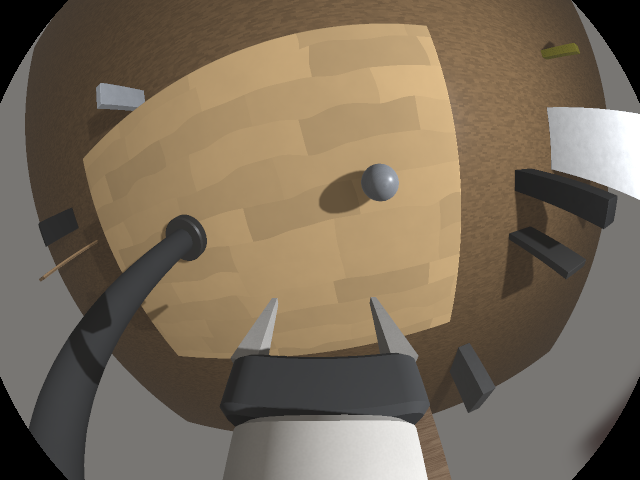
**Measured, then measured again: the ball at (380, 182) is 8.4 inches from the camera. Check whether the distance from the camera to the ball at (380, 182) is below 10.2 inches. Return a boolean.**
True

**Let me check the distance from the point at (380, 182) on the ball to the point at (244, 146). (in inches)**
6.5 inches.

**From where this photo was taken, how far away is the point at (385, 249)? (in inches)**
11.4 inches.

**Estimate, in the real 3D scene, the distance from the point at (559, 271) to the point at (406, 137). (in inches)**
49 inches.

